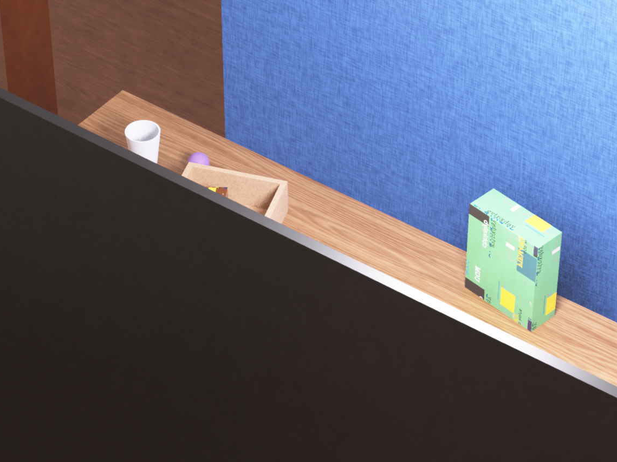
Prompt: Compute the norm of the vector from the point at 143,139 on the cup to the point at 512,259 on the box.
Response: 2.8 ft

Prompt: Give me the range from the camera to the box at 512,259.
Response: 14.4 ft

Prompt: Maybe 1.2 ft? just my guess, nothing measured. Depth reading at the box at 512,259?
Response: 14.4 ft

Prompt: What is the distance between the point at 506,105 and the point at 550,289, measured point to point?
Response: 1.8 ft

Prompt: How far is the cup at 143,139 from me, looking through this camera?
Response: 15.8 ft

